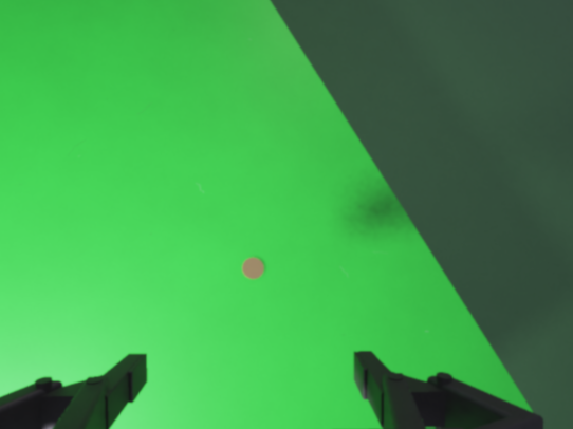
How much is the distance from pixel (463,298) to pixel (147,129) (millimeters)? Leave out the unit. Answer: 1099
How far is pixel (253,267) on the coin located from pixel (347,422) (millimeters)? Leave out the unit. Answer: 143
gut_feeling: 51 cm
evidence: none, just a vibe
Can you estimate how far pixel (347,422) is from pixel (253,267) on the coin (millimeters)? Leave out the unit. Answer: 143
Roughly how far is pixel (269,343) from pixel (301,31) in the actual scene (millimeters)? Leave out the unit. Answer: 1344
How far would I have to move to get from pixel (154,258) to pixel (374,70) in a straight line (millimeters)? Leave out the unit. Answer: 1316
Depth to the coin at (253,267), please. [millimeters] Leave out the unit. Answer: 321
